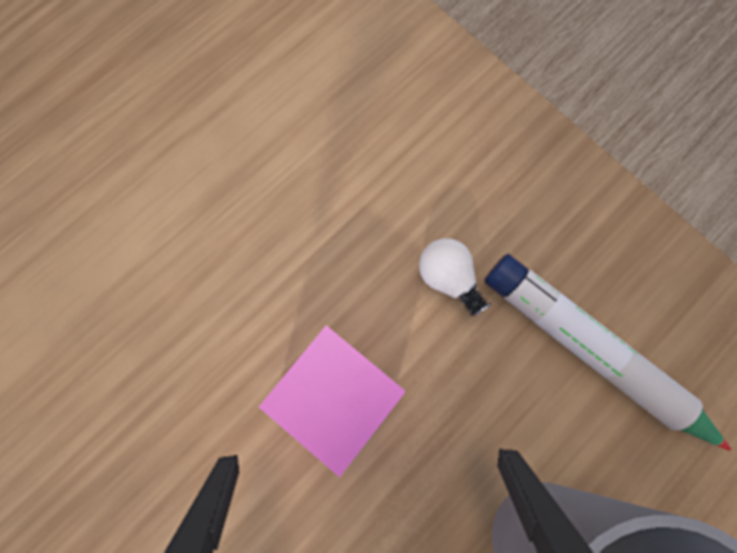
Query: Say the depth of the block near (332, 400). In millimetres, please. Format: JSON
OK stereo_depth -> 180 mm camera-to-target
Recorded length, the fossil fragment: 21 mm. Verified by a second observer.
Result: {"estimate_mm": 180}
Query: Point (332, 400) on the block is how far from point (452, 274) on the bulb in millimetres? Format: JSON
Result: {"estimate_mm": 76}
